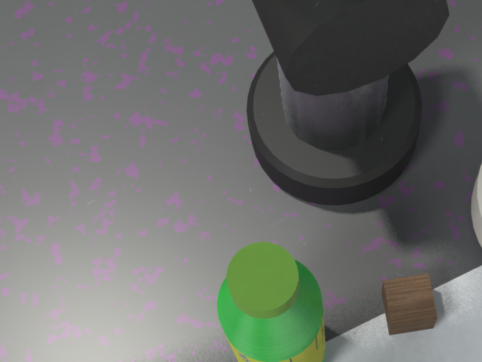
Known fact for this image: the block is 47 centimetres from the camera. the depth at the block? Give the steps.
Depth ≈ 47.0 cm (your figure)
So the depth is 47.0 cm.
